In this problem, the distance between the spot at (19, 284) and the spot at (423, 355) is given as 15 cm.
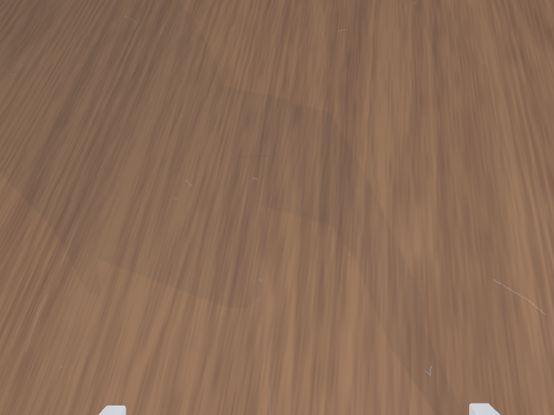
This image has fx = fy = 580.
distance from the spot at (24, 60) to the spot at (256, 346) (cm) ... 23.9
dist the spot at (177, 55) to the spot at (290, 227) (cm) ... 13.4
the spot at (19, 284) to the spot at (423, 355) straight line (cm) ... 15
